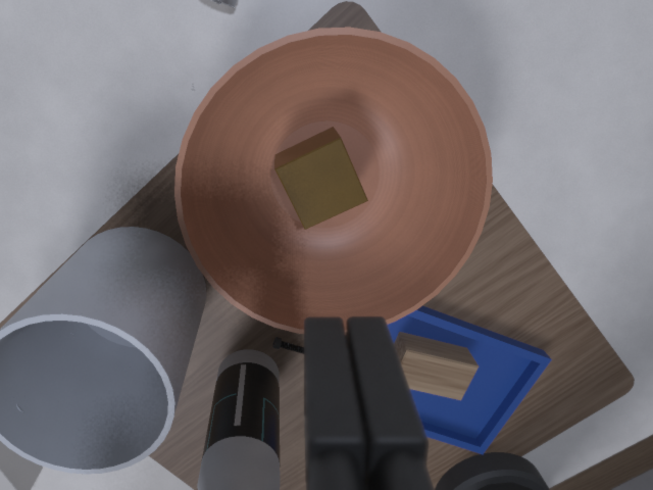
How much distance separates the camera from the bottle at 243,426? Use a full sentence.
The bottle at 243,426 has a depth from the camera of 0.266 m.
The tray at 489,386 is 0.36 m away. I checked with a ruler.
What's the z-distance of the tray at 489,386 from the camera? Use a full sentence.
The tray at 489,386 has a depth from the camera of 0.36 m.
